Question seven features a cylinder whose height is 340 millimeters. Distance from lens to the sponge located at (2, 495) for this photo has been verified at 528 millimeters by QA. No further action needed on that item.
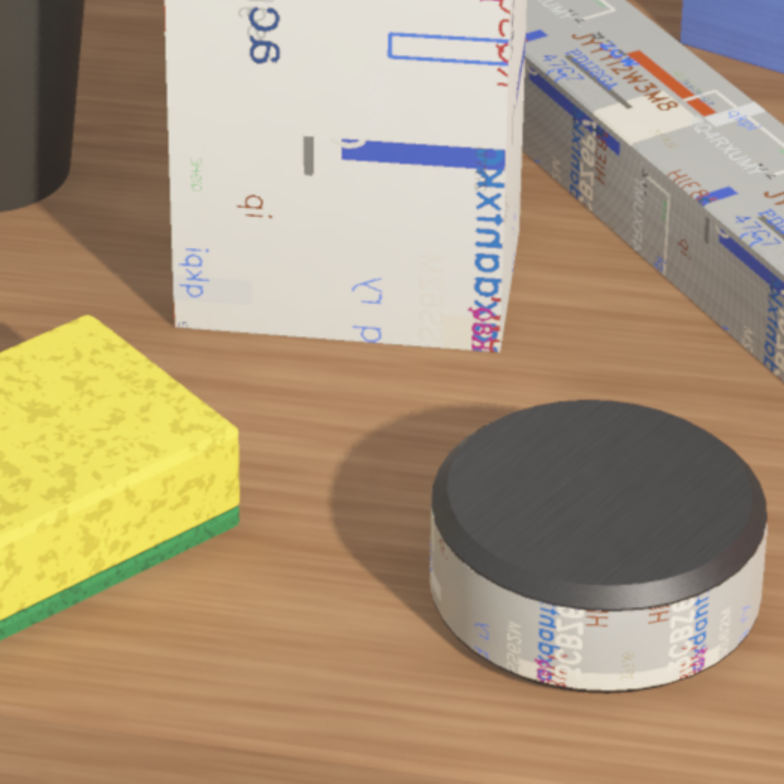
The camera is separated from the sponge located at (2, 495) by 528 millimeters.
